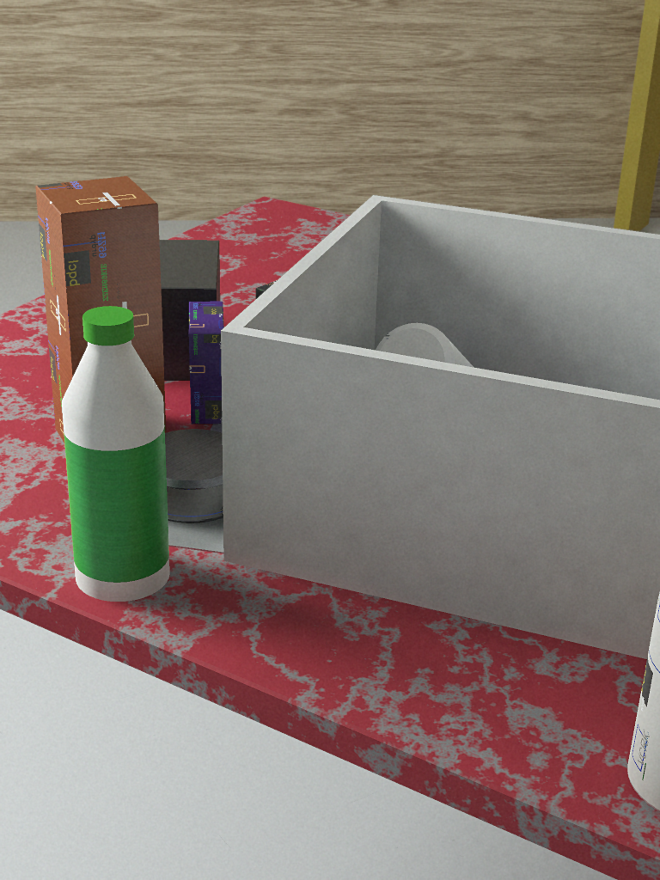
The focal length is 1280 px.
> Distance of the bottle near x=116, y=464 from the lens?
Maybe 78 centimeters.
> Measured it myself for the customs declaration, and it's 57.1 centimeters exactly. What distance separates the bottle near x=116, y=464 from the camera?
It's 57.1 centimeters away.
